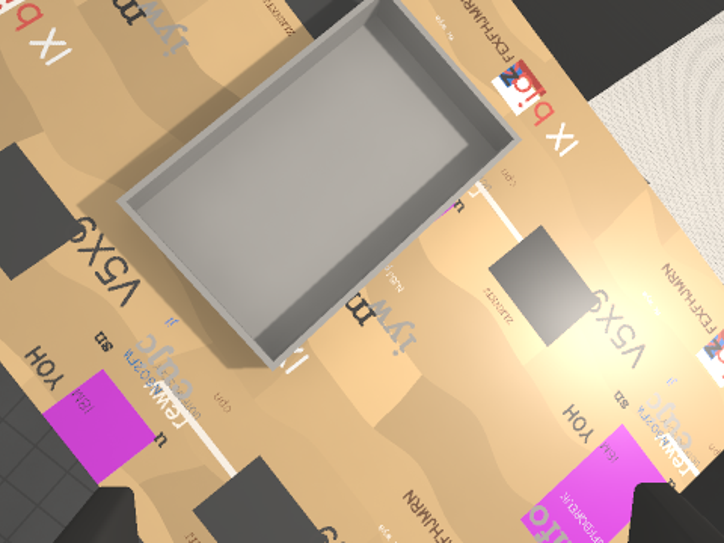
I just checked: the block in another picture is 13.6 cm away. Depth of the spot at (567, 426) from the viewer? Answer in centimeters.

42.9

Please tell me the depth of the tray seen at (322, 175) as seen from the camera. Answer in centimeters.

41

